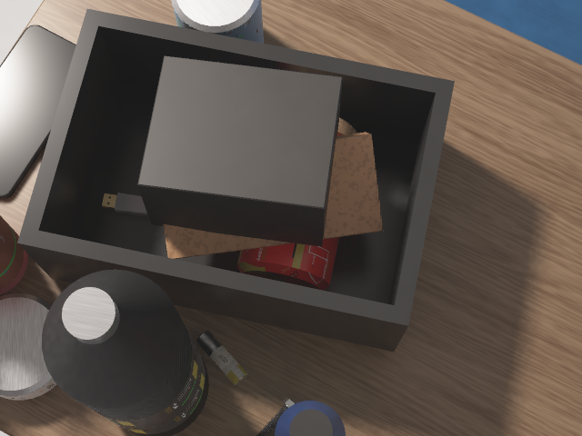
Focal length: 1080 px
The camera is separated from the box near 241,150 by 0.78 m.
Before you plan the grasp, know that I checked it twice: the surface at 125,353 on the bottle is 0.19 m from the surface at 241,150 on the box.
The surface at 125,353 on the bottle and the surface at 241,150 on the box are 0.19 m apart.
